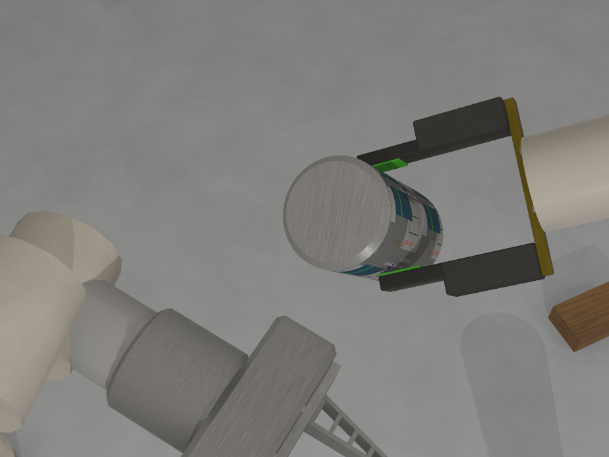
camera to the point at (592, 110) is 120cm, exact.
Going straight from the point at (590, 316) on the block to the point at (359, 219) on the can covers 49.1cm.
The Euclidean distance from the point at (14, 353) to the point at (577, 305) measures 66.8cm.
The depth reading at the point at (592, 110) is 120cm.
